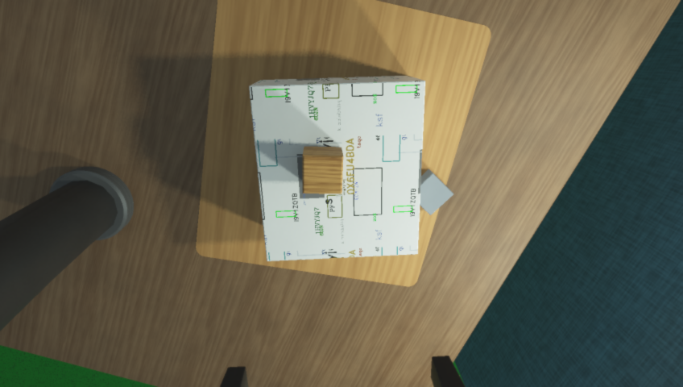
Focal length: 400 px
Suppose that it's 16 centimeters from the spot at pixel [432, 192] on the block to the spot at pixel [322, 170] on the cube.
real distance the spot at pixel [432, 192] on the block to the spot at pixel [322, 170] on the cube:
16 centimeters.
